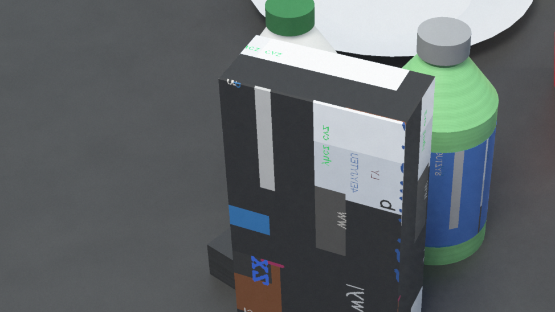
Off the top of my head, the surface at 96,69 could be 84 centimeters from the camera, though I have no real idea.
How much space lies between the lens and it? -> 90 centimeters
